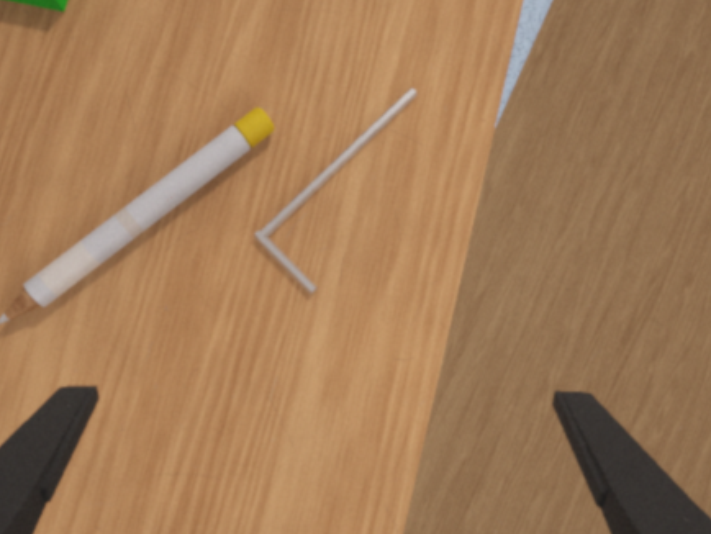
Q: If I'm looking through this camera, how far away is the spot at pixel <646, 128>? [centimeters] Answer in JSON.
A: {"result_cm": 104.5}
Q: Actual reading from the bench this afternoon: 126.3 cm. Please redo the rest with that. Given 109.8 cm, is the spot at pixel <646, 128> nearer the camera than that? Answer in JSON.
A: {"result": false}
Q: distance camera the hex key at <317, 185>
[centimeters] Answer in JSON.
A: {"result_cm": 33.4}
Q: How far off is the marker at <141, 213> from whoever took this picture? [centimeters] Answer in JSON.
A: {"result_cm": 32}
